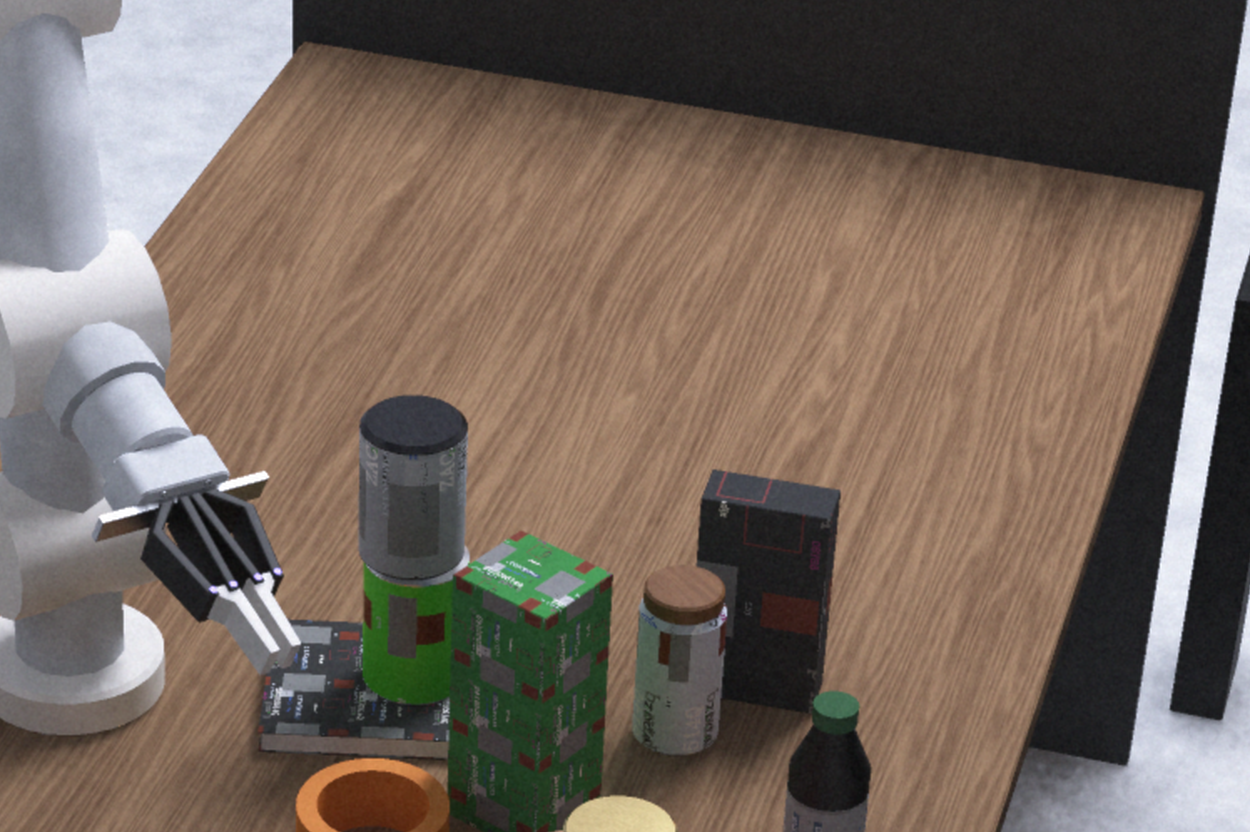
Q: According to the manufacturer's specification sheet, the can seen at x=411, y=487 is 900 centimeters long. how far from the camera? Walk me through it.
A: 900 centimeters can't be right, so I'll go by the picture.
Actual size ≈ 12.7 cm
Endpoints: (411, 580), (414, 395)
Apparent size = √((414 - 411)² + (580 - 395)²) = 185 px
Focal length ≈ 3880 px
Depth = focal length · actual size / apparent size = 3880 · 12.7 / 185 = 266.4 cm
